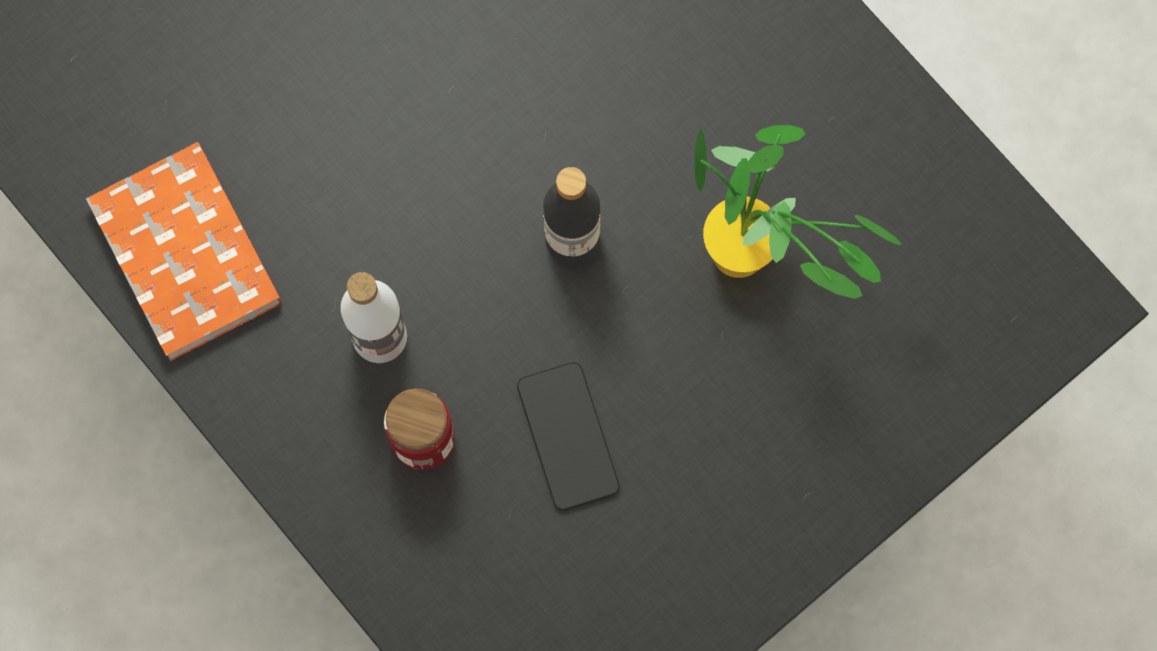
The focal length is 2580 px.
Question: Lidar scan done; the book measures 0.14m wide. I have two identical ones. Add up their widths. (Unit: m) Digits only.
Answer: 0.28

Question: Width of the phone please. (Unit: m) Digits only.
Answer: 0.07

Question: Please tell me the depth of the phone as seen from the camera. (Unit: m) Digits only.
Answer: 2.84

